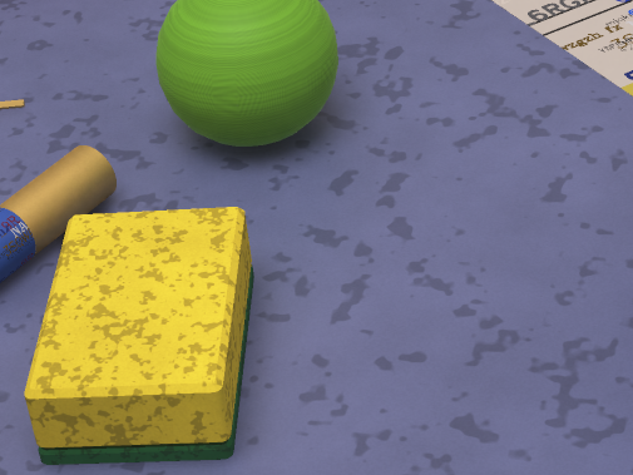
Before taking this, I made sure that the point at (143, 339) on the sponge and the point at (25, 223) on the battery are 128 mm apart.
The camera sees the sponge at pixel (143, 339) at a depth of 725 mm.
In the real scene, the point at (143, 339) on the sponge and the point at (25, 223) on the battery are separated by 128 mm, point to point.
